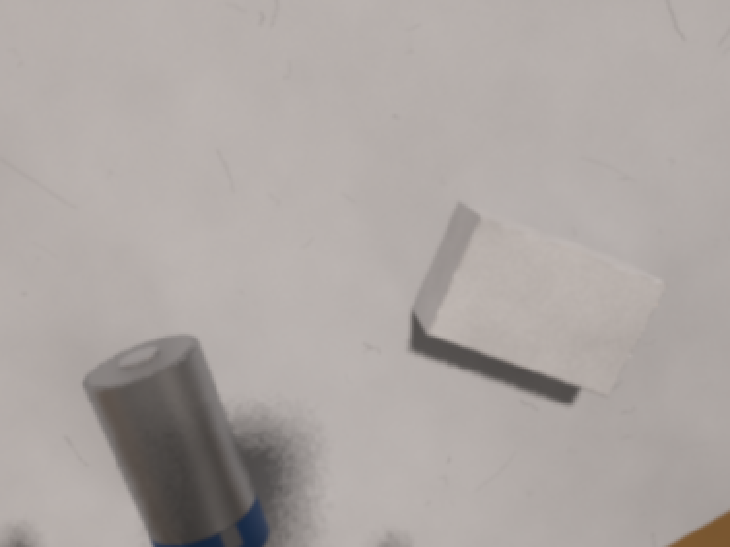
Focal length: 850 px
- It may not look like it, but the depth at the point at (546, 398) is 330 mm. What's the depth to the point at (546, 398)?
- 330 mm
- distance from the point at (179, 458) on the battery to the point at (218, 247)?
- About 77 mm
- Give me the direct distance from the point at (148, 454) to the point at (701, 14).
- About 230 mm
